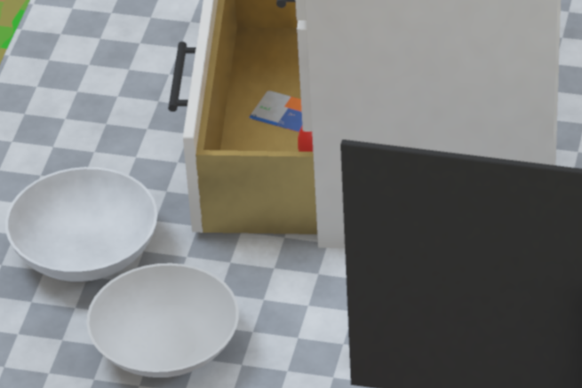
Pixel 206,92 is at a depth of 3.12 metres.
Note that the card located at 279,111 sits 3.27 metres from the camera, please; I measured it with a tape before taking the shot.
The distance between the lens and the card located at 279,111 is 3.27 metres.
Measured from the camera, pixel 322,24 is 2.89 metres away.
